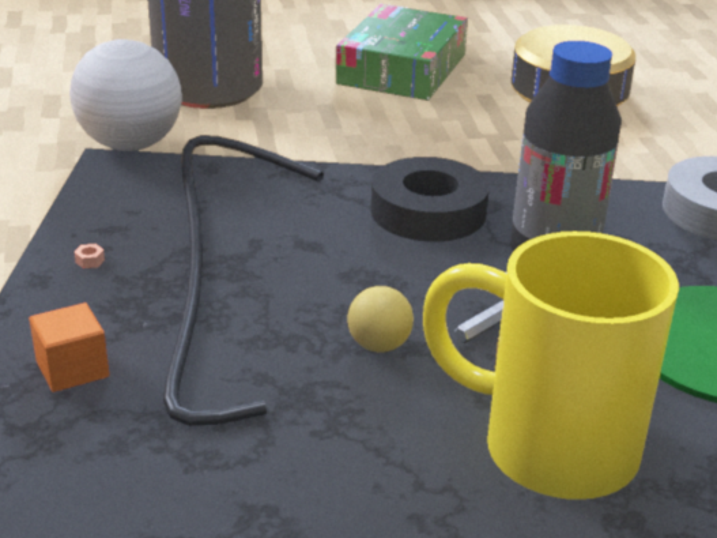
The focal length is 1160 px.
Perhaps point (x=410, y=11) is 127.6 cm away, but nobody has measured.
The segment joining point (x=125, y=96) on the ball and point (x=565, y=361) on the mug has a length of 35.4 cm.
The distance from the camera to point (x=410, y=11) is 87.4 cm.
